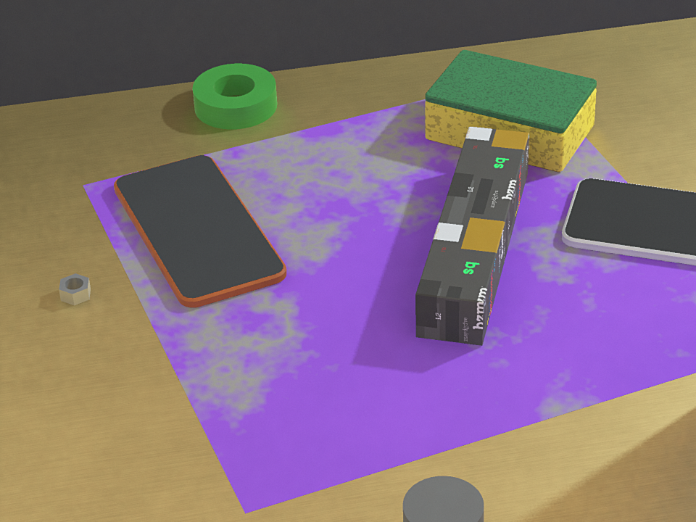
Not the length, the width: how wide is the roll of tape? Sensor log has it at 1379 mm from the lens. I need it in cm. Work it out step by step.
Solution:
Distance = 137.9 cm, as given
Opposite edges: (194, 99), (275, 93)
Apparent size = √((275 - 194)² + (99 - 93)²) = 81 px
Focal length ≈ 1770 px
Physical size = distance × apparent size / focal length = 137.9 × 81 / 1770 = 6.3 cm
